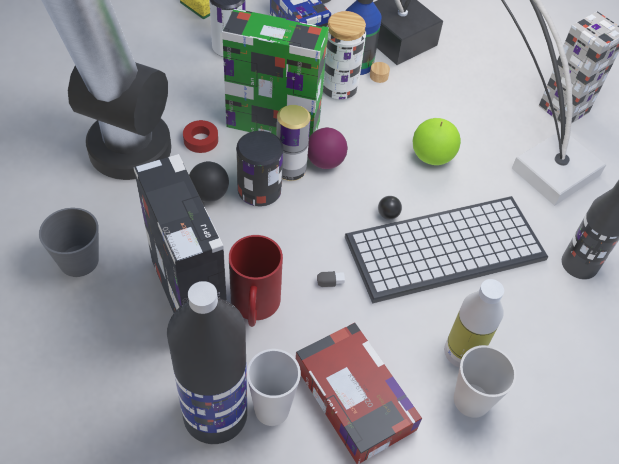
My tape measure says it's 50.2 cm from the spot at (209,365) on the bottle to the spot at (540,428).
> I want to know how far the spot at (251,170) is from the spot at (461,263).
around 36 cm
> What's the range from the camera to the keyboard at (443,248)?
around 121 cm
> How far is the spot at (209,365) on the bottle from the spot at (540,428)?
50.2 cm
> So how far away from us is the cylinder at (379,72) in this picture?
around 144 cm
